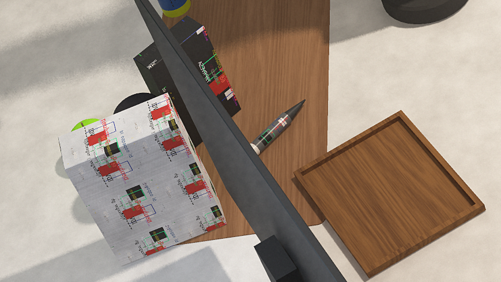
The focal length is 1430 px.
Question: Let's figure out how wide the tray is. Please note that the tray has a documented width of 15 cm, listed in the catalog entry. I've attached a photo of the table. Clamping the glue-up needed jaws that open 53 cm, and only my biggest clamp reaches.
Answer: 15 cm

